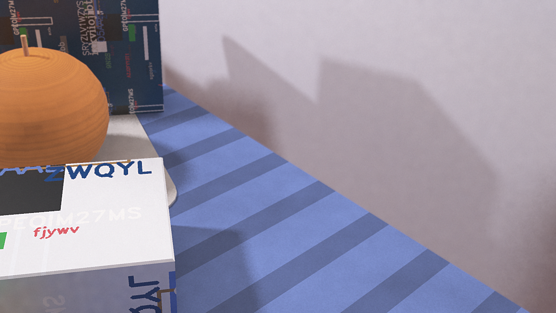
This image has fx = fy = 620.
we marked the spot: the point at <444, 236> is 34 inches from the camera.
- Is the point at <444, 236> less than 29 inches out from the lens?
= No.
